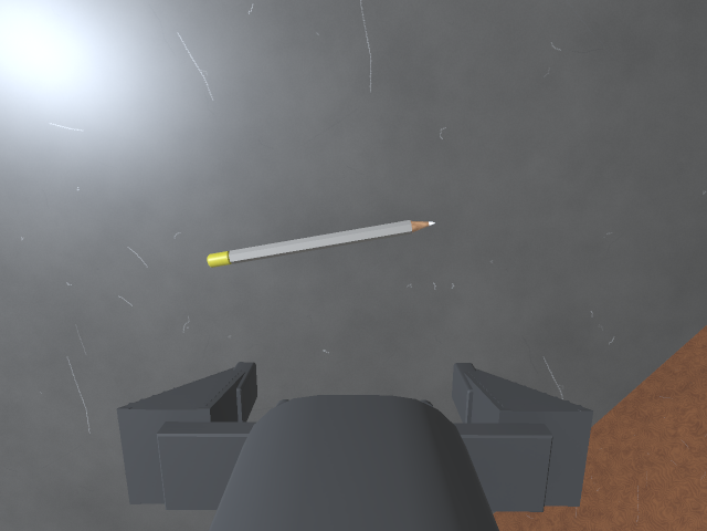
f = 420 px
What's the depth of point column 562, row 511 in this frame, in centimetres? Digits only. 59
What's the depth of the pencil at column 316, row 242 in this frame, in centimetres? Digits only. 24.5
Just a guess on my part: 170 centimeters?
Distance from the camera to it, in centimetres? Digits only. 24.5
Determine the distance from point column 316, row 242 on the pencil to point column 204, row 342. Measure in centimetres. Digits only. 9.9
